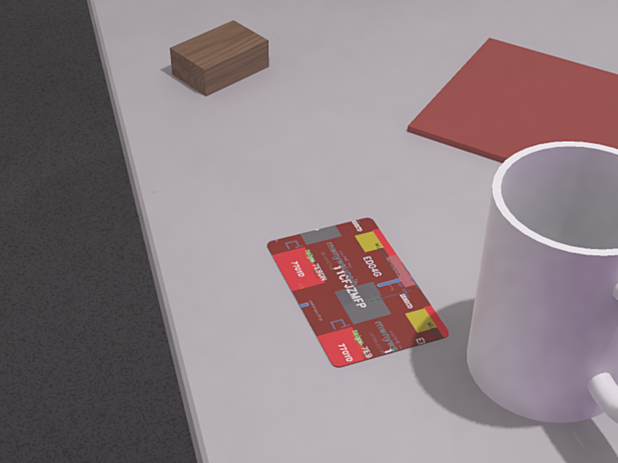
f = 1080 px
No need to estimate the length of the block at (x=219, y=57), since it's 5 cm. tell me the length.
5 cm

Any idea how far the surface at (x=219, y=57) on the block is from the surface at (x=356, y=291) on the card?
17.3 cm

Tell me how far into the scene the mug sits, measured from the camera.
35.5 cm

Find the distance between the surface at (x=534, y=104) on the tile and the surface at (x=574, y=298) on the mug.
21.5 cm

